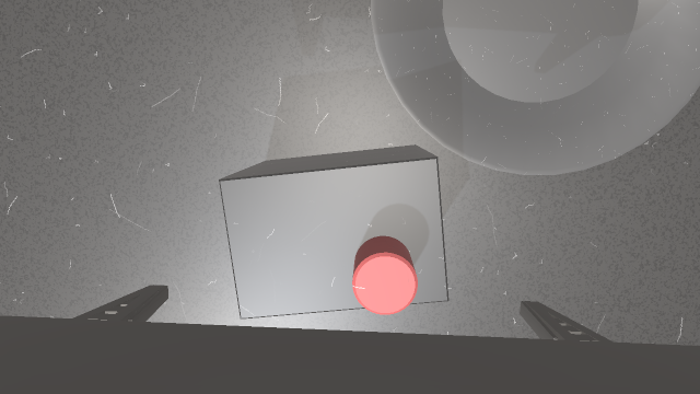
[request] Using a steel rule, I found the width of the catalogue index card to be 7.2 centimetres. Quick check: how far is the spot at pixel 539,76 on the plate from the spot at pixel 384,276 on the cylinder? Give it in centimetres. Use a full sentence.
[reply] A straight line from the spot at pixel 539,76 on the plate to the spot at pixel 384,276 on the cylinder would be 17.6 centimetres long.
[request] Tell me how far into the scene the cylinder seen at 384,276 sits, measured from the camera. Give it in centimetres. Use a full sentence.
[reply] The distance between the lens and the cylinder seen at 384,276 is 17.8 centimetres.
